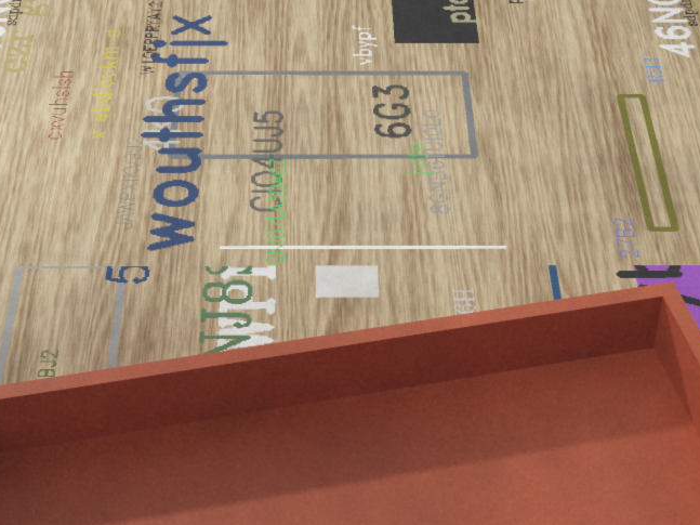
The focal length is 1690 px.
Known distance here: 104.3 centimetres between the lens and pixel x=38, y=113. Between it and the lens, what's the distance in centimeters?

104.3

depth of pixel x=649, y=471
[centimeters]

82.9

